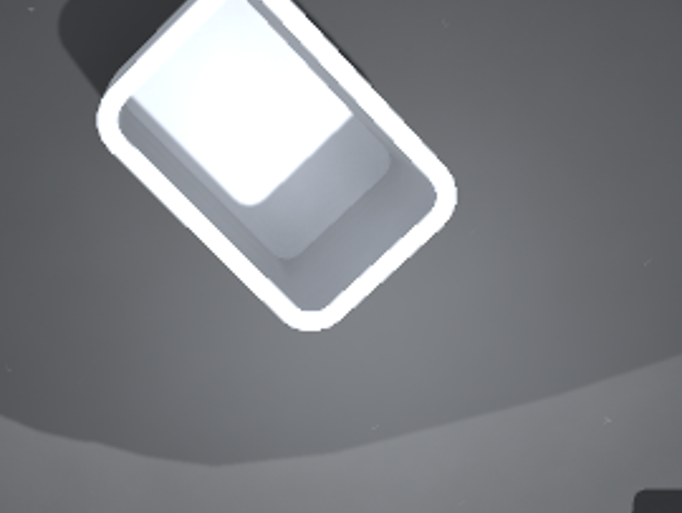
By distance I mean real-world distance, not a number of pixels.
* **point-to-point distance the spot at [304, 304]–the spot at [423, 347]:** 9.8 cm
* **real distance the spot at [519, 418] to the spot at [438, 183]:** 15.4 cm
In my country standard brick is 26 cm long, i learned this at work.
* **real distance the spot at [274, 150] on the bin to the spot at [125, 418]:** 13.3 cm
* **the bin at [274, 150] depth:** 40.5 cm
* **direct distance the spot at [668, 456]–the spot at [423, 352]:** 12.3 cm
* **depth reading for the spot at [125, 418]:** 42.7 cm
